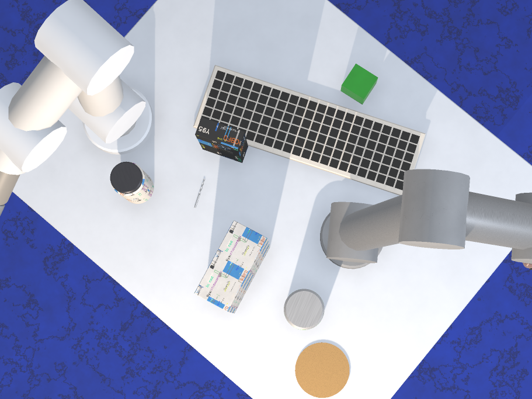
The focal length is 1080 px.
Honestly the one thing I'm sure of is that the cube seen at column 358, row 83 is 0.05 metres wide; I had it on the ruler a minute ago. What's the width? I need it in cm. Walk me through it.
True span ≈ 5.0 cm (as stated)
No estimate is needed, so the answer is 5.0 cm.
